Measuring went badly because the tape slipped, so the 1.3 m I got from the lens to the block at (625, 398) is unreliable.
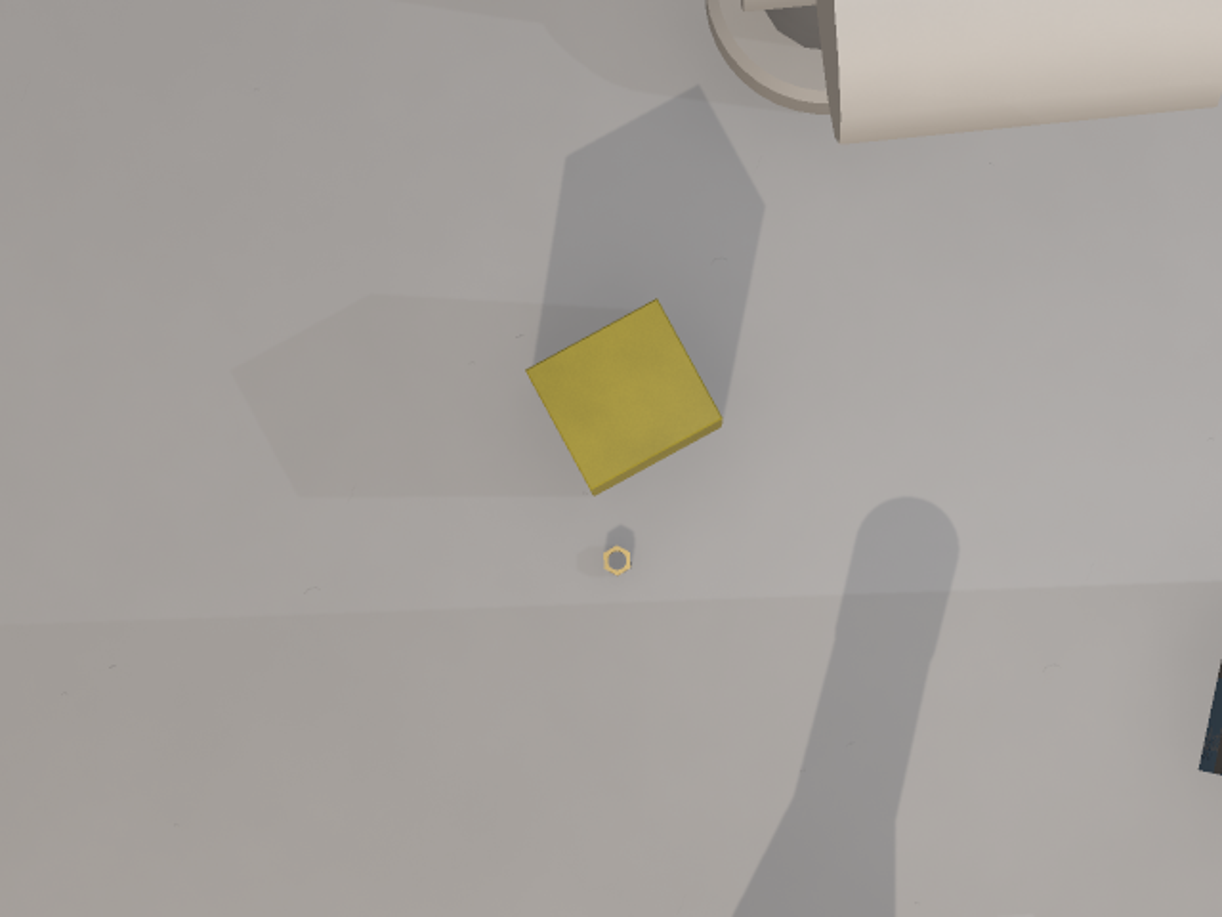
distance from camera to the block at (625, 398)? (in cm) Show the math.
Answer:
Physical size ≈ 5.2 cm
Endpoints: (560, 432), (691, 361)
Size in the image = √((691 − 560)² + (432 − 361)²) = 149 px
Focal length ≈ 3900 px
Distance from the camera = focal length × physical size ÷ size in the image = 3900 × 5.2 ÷ 149 = 136.1 cm
